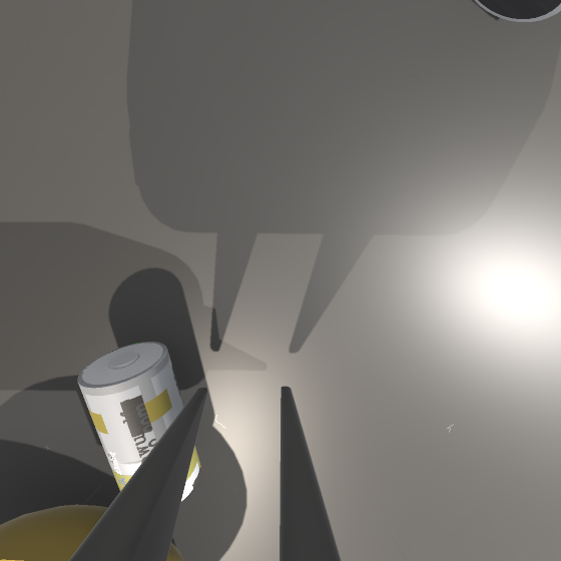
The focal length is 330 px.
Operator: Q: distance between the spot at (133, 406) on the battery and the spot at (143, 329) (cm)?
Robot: 3.6 cm
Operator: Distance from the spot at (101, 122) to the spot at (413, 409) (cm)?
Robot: 17.5 cm
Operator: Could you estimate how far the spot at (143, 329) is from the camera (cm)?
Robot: 14.3 cm
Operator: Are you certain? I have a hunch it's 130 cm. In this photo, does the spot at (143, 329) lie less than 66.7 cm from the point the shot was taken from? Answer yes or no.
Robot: yes
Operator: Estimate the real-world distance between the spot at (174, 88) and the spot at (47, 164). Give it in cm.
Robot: 5.7 cm
